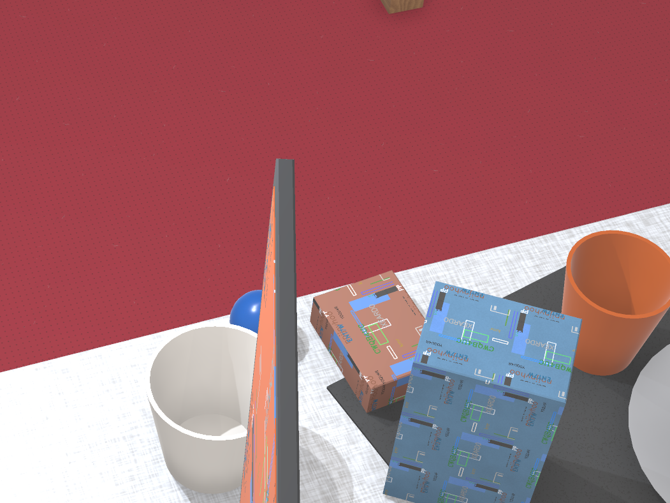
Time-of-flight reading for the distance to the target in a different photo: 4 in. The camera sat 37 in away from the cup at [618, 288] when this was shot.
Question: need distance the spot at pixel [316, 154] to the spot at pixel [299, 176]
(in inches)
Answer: approx. 1.6 in

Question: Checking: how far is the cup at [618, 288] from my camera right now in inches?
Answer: 37 in

